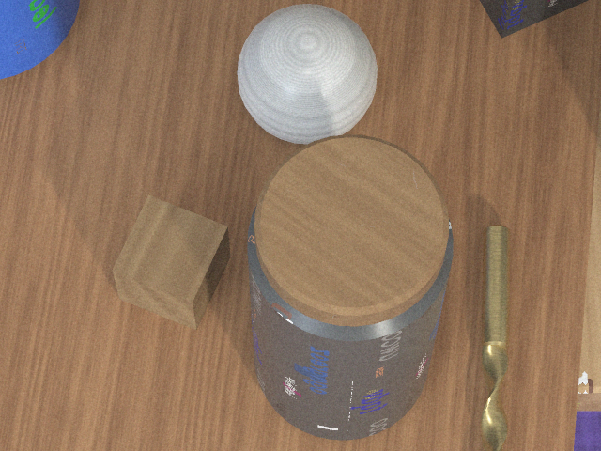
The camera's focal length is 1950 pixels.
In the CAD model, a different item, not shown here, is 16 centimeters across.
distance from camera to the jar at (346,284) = 62.8 centimeters
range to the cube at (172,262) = 75.2 centimeters
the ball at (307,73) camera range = 76 centimeters
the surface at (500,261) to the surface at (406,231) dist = 15.1 centimeters
